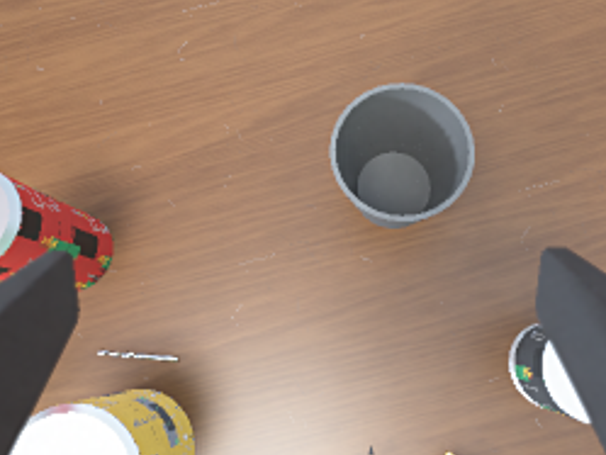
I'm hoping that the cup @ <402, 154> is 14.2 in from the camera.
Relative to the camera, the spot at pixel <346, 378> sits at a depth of 16.9 in.
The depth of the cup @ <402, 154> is 17.6 in.
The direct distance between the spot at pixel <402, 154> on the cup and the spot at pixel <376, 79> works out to 2.4 in.
